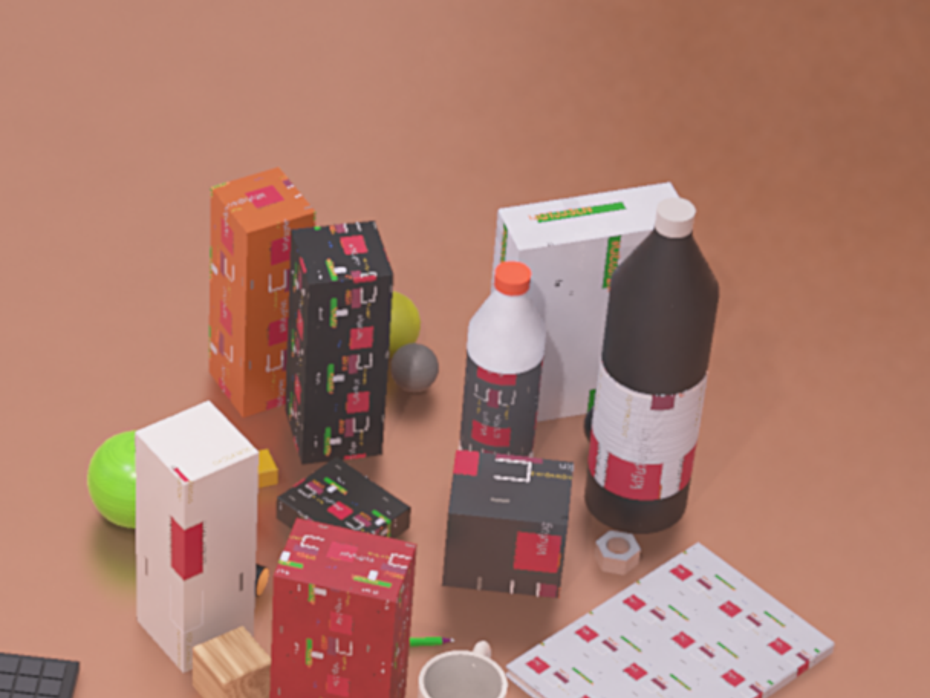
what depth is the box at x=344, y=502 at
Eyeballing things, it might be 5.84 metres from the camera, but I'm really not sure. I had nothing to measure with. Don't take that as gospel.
2.73 metres
